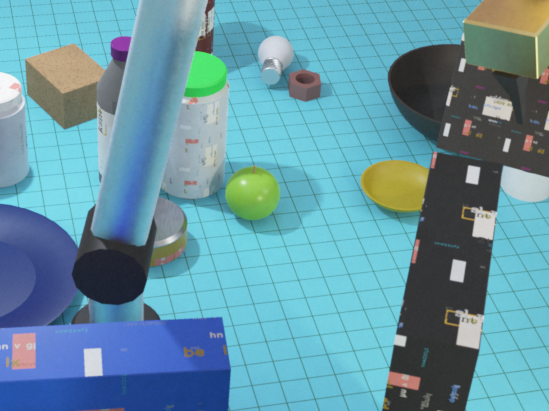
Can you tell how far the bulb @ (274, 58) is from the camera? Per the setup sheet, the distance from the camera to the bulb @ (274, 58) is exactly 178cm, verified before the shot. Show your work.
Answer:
Depth ~ 178.0 cm (from the question)
Answer: 178.0 cm
